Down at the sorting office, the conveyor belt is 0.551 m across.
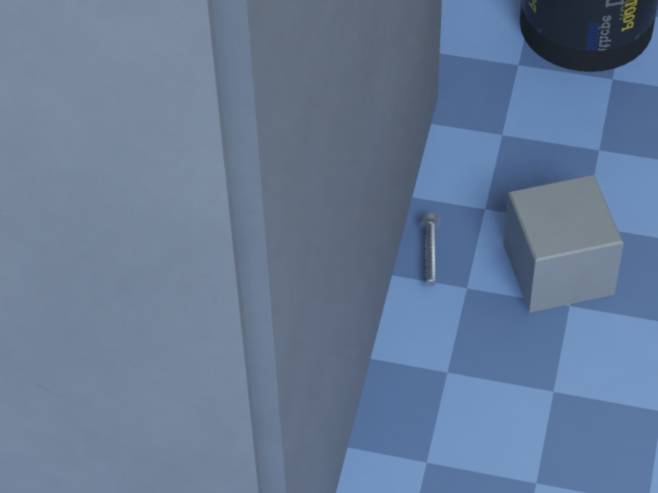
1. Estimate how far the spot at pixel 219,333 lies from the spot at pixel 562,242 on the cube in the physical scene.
About 0.271 m.
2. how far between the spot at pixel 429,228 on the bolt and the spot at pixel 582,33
About 0.128 m.
